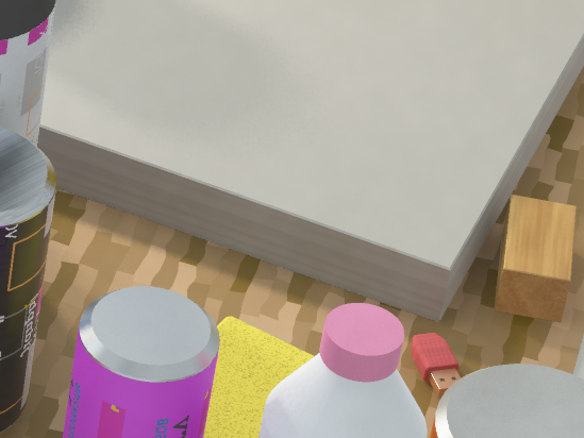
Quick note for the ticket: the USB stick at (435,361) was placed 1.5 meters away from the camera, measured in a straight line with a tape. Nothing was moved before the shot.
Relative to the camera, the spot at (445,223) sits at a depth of 1.5 meters.
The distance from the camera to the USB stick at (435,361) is 1.5 meters.
